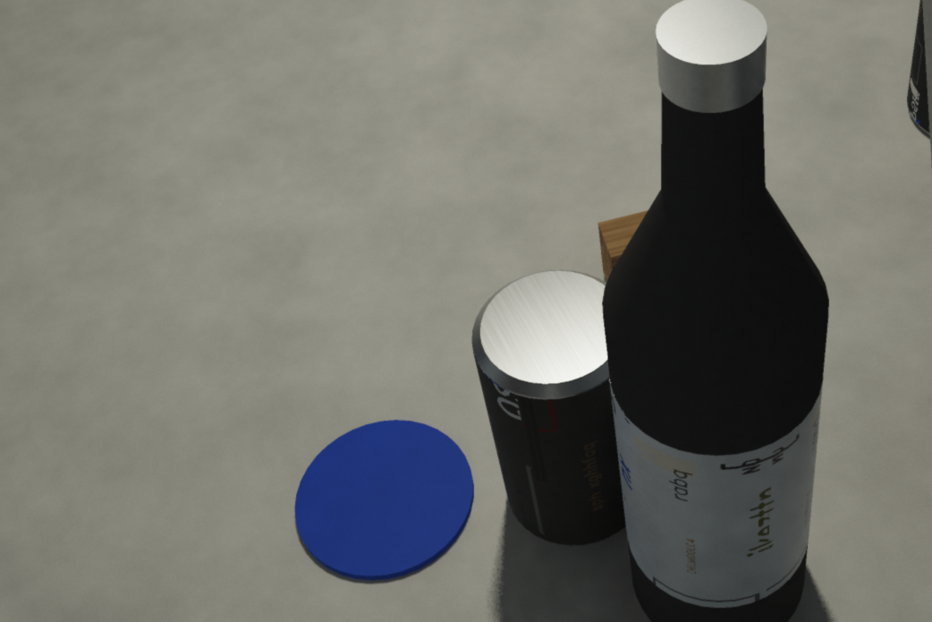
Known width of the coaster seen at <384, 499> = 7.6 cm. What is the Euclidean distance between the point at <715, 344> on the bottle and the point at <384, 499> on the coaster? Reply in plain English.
Between the point at <715, 344> on the bottle and the point at <384, 499> on the coaster, the distance is 23.4 cm.

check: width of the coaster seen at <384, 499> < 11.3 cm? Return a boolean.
True

